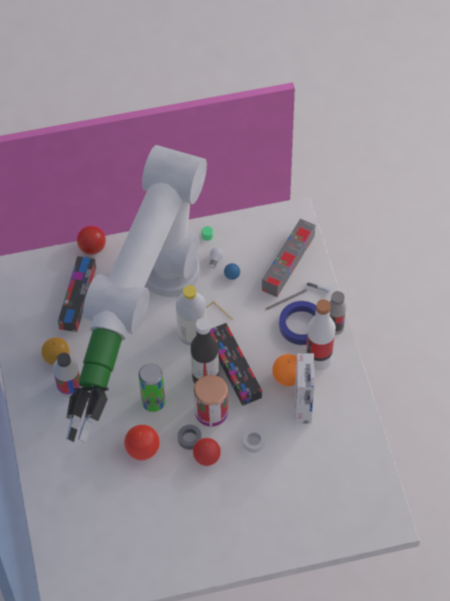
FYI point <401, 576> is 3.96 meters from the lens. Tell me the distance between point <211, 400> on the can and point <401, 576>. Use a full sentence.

The segment joining point <211, 400> on the can and point <401, 576> has a length of 1.08 meters.

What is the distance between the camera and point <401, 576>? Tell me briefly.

The z-distance from the camera to point <401, 576> is 3.96 meters.

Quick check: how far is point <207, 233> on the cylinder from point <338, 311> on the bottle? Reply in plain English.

Straight-line distance, point <207, 233> on the cylinder to point <338, 311> on the bottle: 0.39 meters.

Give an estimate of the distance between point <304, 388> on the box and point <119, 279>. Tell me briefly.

Point <304, 388> on the box and point <119, 279> are 0.45 meters apart.

